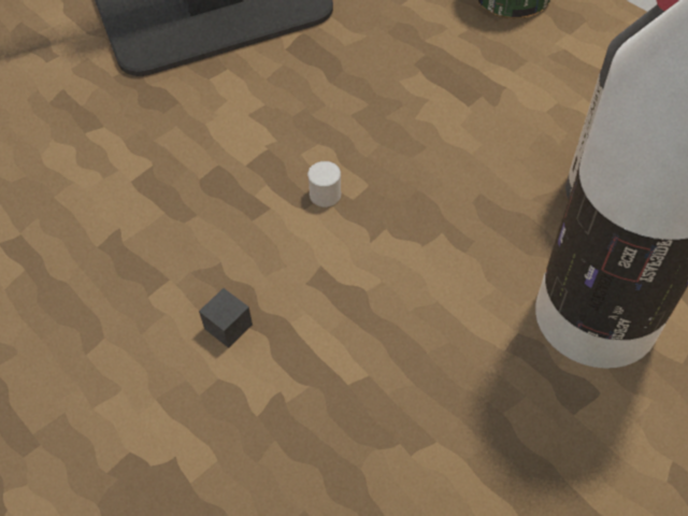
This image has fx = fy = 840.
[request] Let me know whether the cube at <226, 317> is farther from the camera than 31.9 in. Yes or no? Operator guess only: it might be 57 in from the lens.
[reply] no
